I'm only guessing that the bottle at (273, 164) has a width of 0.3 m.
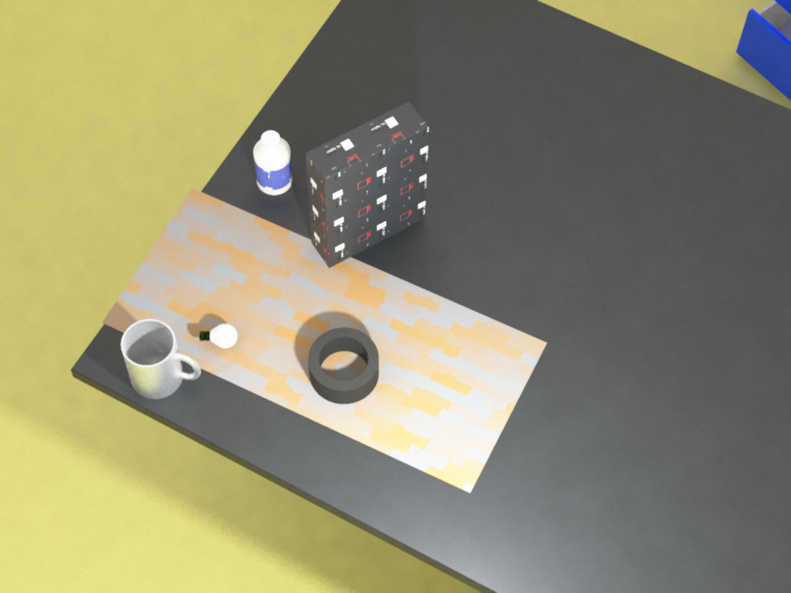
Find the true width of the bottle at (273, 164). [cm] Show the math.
Distance ≈ 265.2 cm
Edges: (255, 164), (290, 160)
Size in pixels = √((290 − 255)² + (164 − 160)²) = 35 px
Focal length ≈ 1640 px
Real size = distance × size in pixels ÷ focal length = 265.2 × 35 ÷ 1640 = 5.7 cm
